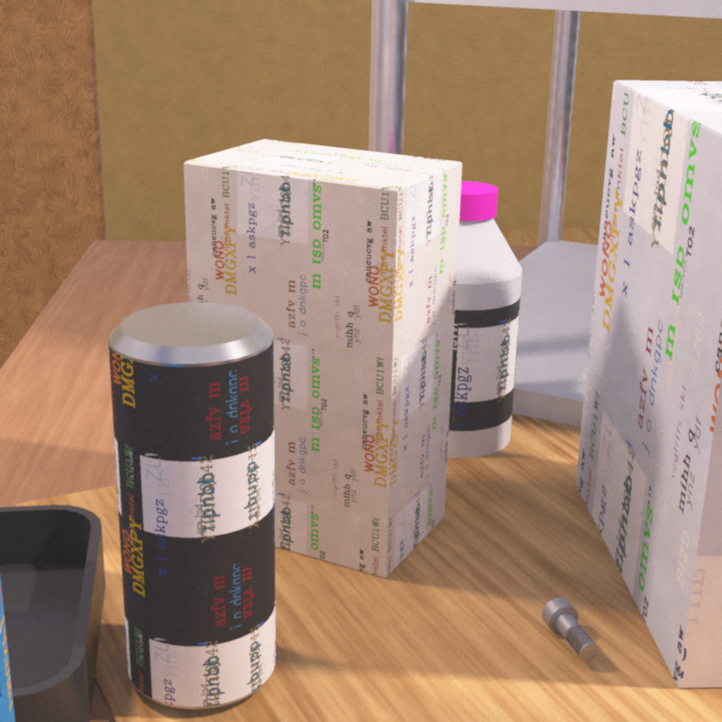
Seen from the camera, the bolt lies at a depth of 17.5 in.
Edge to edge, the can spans 2 in.
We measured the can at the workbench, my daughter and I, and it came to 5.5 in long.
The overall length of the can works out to 5.5 in.
